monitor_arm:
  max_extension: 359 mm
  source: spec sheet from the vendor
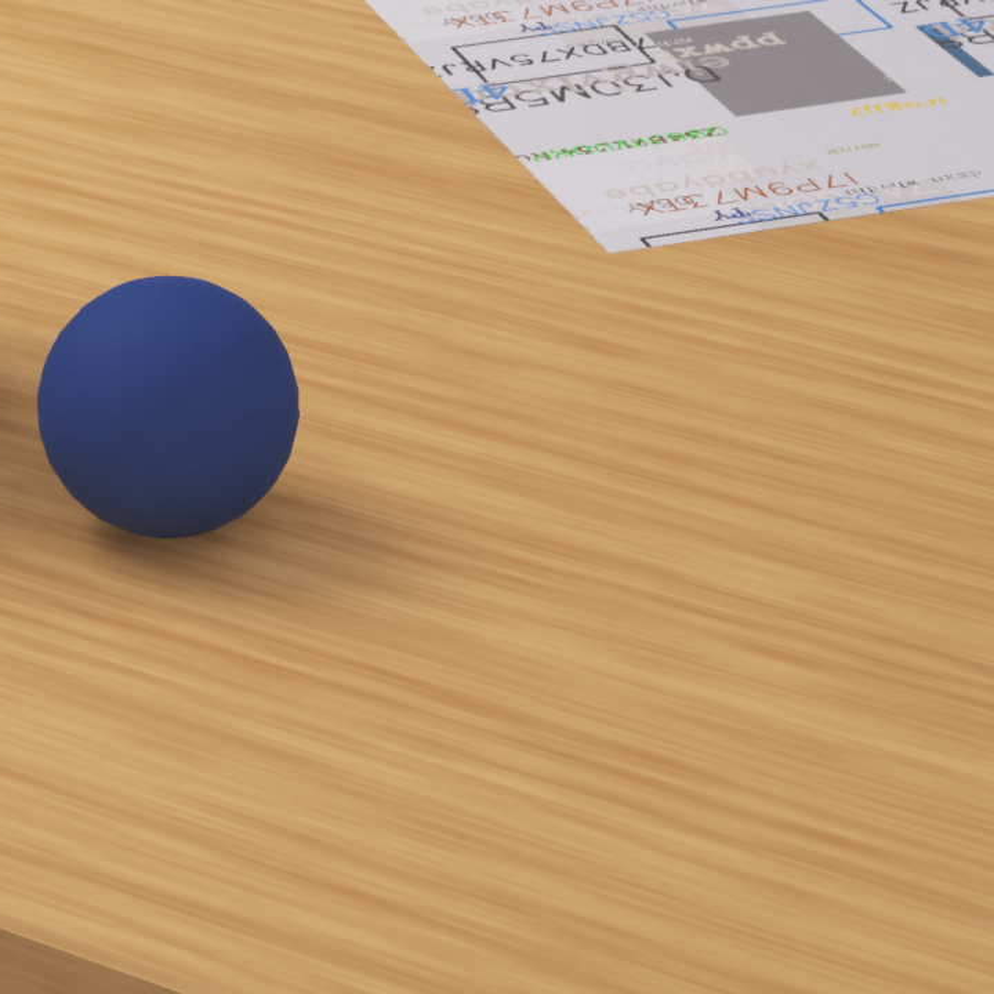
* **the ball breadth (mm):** 56
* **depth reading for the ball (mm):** 962
